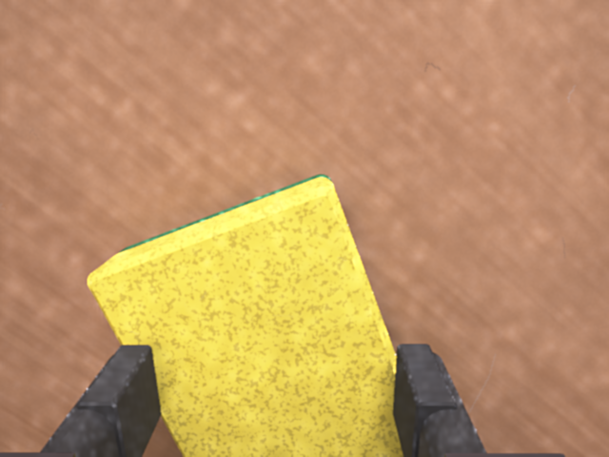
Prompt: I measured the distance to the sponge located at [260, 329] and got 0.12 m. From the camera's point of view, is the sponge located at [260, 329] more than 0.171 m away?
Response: No

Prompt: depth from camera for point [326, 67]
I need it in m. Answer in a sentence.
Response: The camera is separated from point [326, 67] by 0.125 m.

